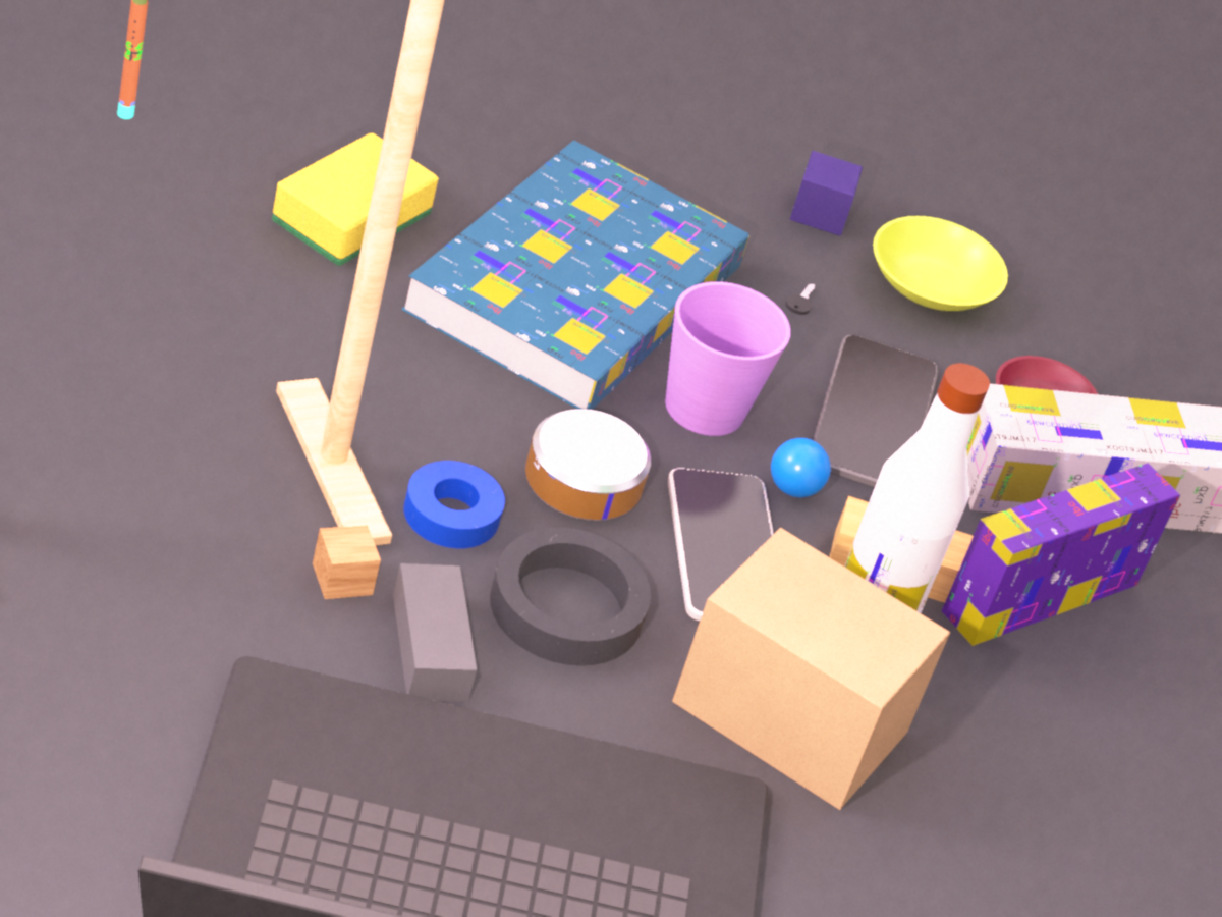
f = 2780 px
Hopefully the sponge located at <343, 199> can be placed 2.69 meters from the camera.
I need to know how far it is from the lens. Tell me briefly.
About 2.1 meters from the camera.
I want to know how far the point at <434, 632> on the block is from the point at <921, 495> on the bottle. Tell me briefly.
Looks like 0.33 meters.
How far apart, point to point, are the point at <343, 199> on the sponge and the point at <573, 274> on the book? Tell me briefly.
approx 0.18 meters
